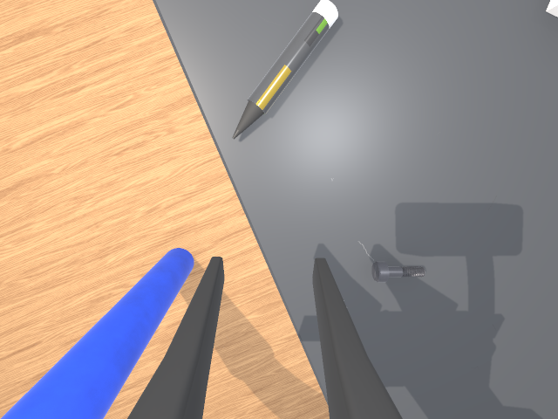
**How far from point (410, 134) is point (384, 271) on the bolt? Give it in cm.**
about 10.1 cm

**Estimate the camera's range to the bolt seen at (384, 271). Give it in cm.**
about 21.3 cm

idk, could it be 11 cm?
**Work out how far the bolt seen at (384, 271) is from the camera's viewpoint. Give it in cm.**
about 21.3 cm

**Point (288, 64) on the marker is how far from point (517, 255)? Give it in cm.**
about 23.1 cm

